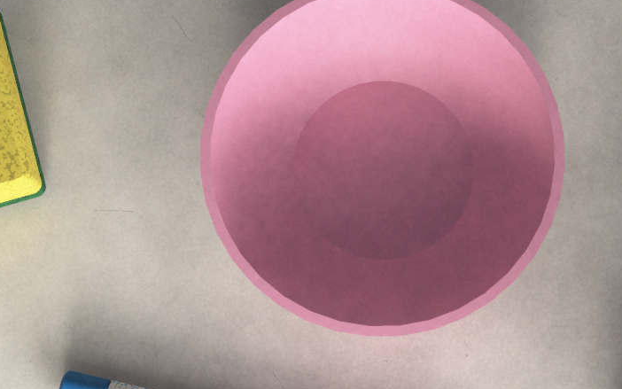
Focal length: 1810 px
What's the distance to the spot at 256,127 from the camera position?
about 551 millimeters
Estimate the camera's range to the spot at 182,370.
about 555 millimeters
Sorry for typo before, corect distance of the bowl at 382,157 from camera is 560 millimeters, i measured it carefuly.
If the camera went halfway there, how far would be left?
280 millimeters
